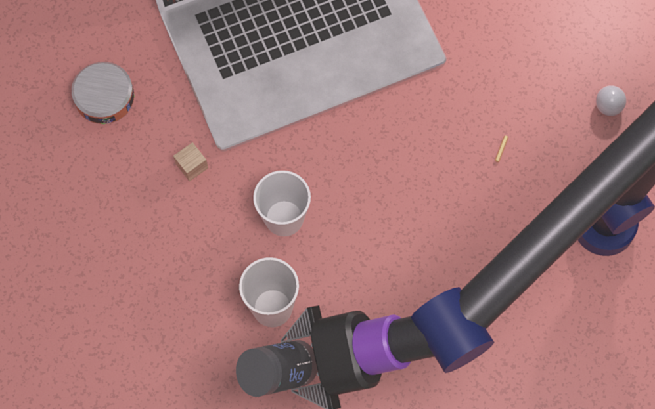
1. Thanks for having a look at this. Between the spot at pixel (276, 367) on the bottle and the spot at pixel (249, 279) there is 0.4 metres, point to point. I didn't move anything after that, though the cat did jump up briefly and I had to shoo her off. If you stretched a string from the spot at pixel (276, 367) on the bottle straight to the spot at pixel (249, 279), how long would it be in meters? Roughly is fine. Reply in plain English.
From the spot at pixel (276, 367) on the bottle to the spot at pixel (249, 279) it is 0.4 metres.
